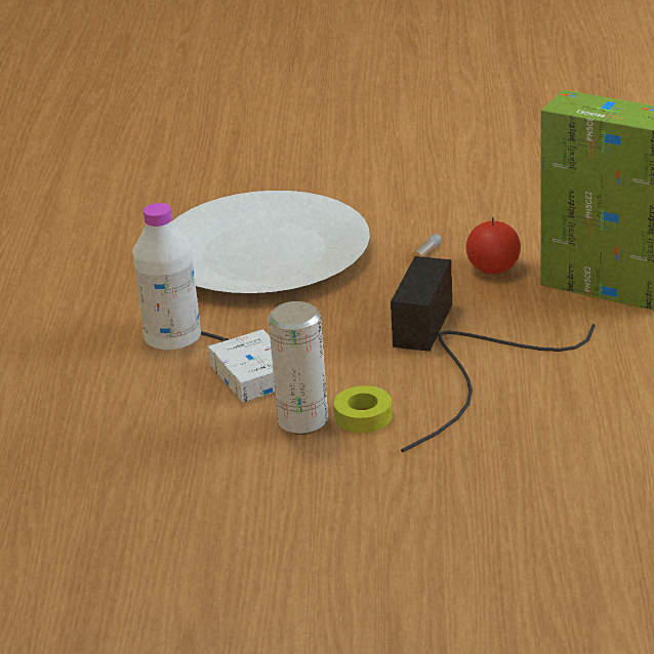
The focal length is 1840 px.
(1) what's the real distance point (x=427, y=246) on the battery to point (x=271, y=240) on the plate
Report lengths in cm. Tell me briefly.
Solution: The distance is about 20 centimetres.
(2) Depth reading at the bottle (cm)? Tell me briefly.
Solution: I'd estimate 201 centimetres.
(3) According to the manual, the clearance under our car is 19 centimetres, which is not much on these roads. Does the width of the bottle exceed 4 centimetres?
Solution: yep
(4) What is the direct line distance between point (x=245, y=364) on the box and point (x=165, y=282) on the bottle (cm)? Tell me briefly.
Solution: They're about 13 centimetres apart.
